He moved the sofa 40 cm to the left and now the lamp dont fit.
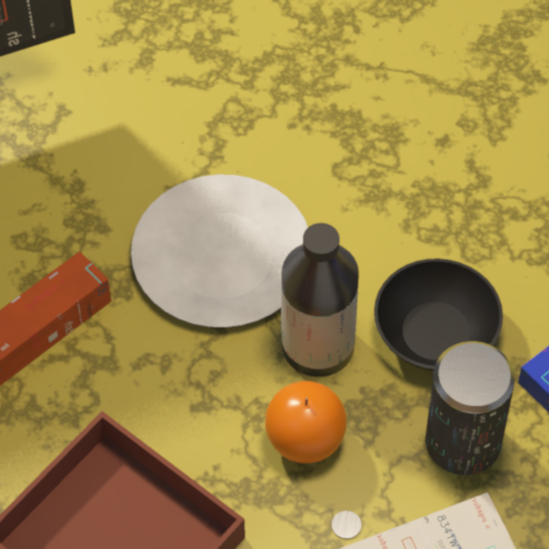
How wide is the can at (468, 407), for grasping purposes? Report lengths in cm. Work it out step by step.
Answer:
Depth ≈ 161.3 cm
Edges: (430, 402), (508, 415)
Size in the image = √((508 − 430)² + (415 − 402)²) = 79 px
Focal length ≈ 1980 px
Physical size = depth × size in the image / focal length = 161.3 × 79 / 1980 = 6.4 cm
